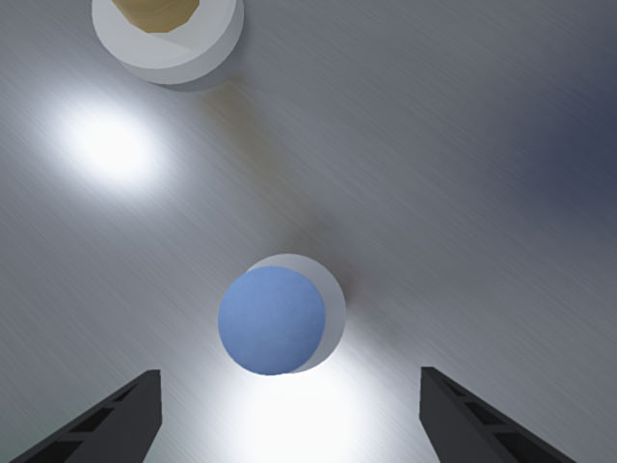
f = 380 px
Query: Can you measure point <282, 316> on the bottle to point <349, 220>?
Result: 118mm
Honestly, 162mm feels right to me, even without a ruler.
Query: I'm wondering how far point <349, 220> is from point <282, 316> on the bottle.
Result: 118mm
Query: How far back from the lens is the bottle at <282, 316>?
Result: 106mm
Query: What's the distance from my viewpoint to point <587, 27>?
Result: 221mm
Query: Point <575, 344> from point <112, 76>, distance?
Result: 309mm
